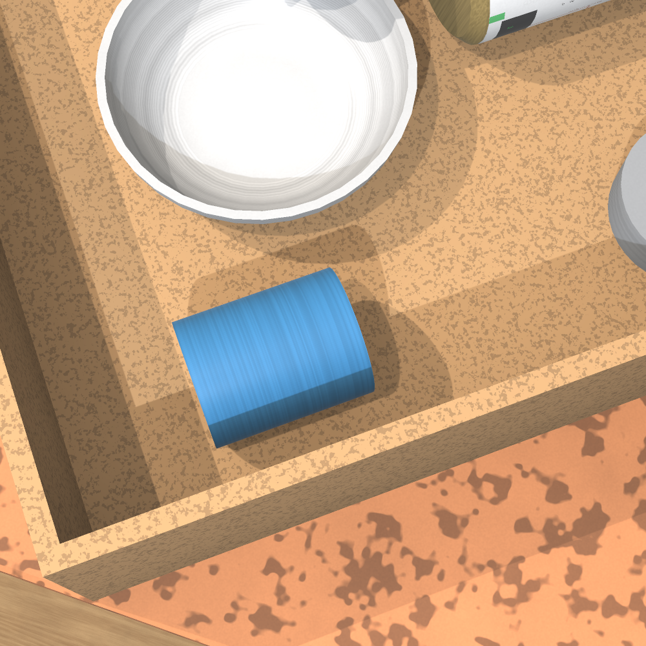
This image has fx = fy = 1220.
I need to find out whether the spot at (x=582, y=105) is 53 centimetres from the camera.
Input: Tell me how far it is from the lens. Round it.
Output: It's roughly 43 centimetres from the lens.
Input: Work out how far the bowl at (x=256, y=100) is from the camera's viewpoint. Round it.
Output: 43 centimetres or so.
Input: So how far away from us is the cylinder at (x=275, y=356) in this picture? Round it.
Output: That's 36 centimetres.
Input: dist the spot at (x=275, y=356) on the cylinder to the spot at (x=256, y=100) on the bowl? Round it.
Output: I'd say 11 centimetres.
